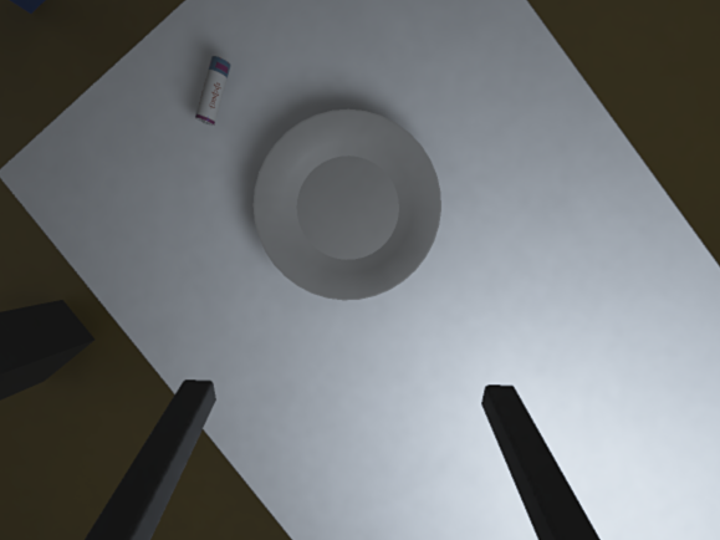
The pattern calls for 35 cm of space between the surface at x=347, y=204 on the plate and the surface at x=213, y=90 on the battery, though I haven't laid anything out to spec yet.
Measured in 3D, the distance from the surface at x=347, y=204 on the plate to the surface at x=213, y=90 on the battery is 19.5 cm.
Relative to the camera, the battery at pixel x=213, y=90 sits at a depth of 40.3 cm.
